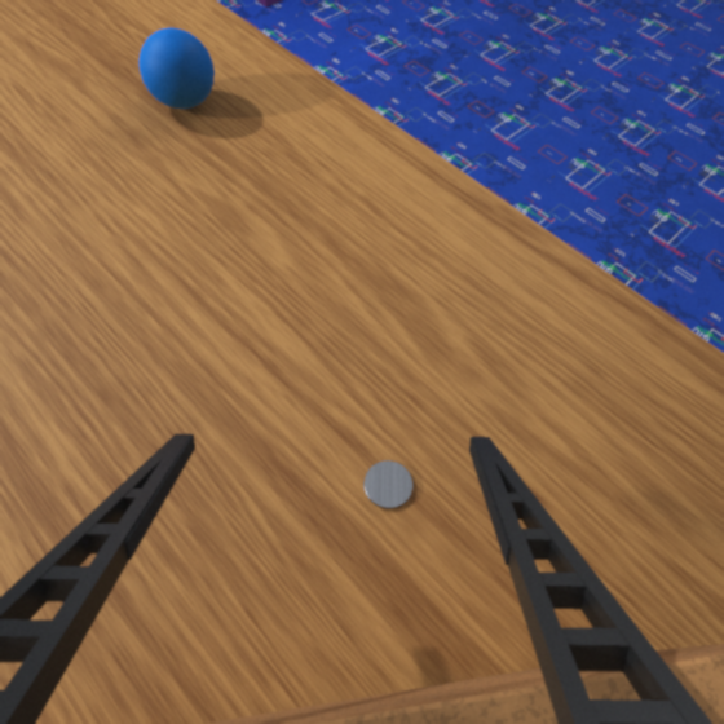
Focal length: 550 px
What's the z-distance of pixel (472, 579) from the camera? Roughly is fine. Approximately 20 centimetres
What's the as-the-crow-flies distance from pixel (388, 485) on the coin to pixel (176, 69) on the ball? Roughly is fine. Approximately 24 centimetres
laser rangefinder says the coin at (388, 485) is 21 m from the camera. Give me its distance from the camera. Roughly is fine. I think there's been a mix-up: it looks like 21 centimetres, not 21 m.
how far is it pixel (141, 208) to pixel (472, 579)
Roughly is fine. Approximately 23 centimetres
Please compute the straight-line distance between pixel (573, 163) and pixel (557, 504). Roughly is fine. Approximately 129 centimetres
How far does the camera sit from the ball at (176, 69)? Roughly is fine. Approximately 29 centimetres
